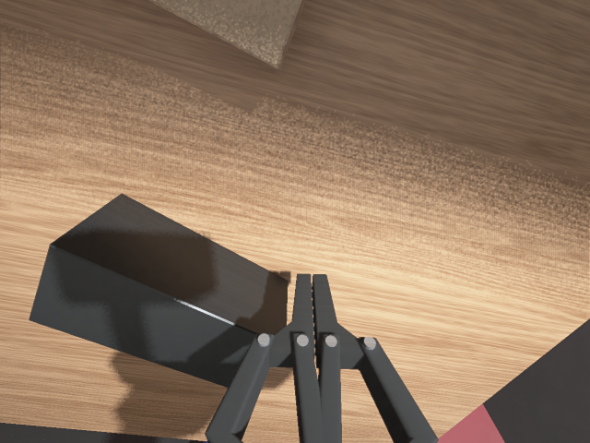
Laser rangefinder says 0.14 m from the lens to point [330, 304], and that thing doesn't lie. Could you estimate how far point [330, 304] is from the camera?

Along the camera's viewing axis, point [330, 304] is 0.14 m out.

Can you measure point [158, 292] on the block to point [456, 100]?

The distance from point [158, 292] on the block to point [456, 100] is 0.204 m.

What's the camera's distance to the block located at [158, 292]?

Along the camera's viewing axis, the block located at [158, 292] is 0.141 m out.

